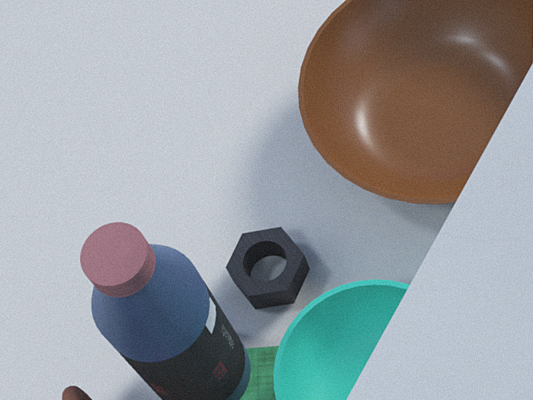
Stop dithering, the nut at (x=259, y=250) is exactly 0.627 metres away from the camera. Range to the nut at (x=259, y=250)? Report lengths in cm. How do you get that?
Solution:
Depth = 62.7 cm, as given
So the depth is 62.7 cm.
